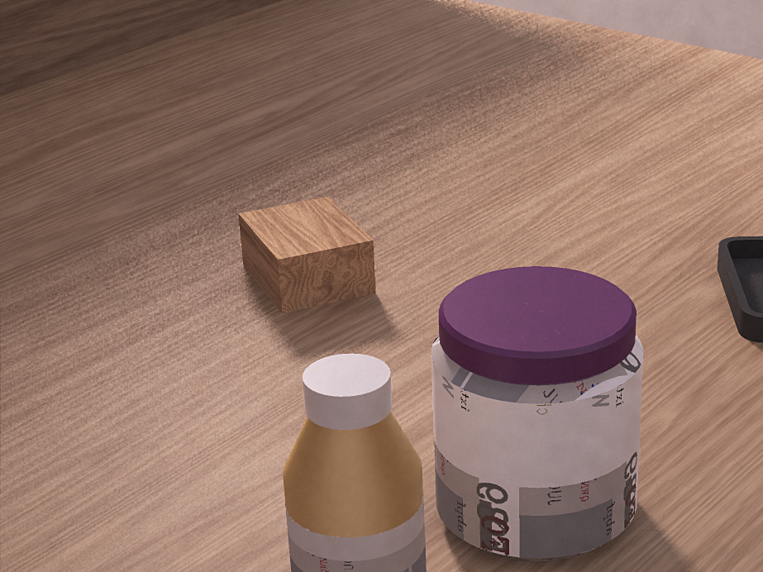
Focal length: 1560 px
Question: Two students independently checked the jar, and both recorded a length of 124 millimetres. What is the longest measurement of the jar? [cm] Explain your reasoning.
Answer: Real span ≈ 12.4 cm (from the question)
There's nothing to calculate: the length is 12.4 cm.
